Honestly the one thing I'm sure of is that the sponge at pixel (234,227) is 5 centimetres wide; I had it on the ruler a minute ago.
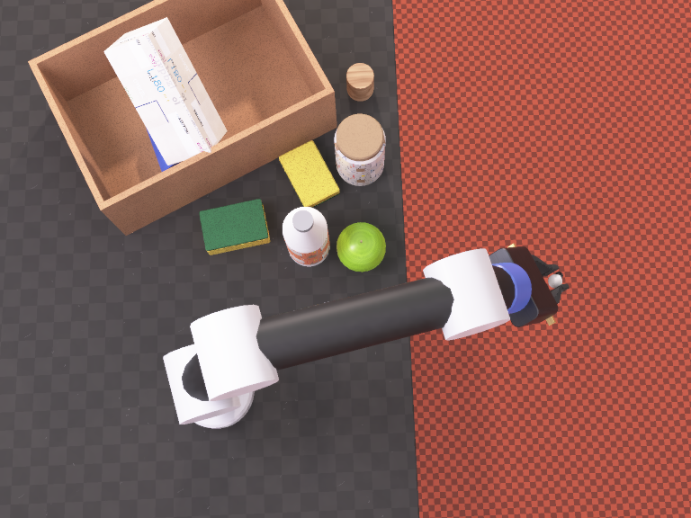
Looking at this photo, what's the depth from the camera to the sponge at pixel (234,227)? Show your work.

Physical span ≈ 5.0 cm (as stated)
Edges: (229, 205), (238, 248)
Span in the image = √((238 − 229)² + (248 − 205)²) = 44 px
Focal length ≈ 1060 px
Depth = focal length × physical span ÷ span in the image = 1060 × 5.0 ÷ 44 = 120.5 cm
